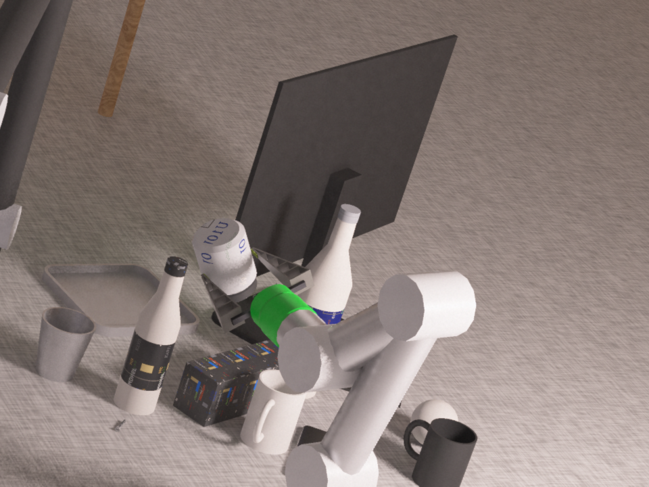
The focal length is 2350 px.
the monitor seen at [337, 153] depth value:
3.57 metres.
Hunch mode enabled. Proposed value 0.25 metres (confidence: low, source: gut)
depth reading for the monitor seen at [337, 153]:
3.57 metres.
